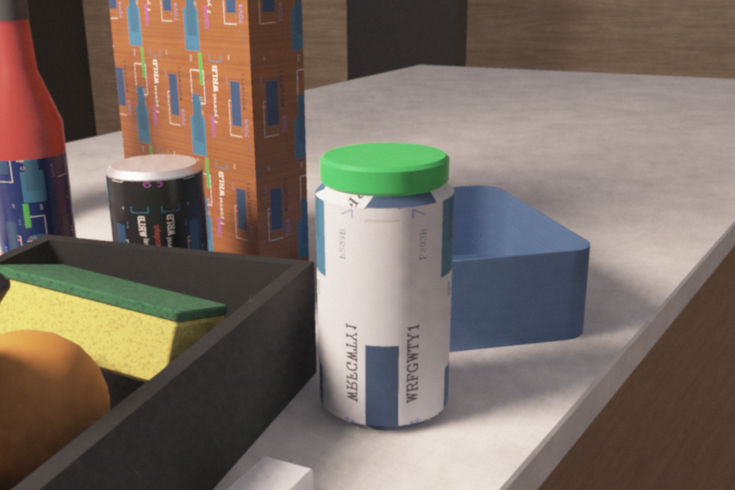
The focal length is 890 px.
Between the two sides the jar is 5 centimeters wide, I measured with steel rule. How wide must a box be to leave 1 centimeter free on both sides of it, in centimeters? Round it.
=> 7 centimeters.
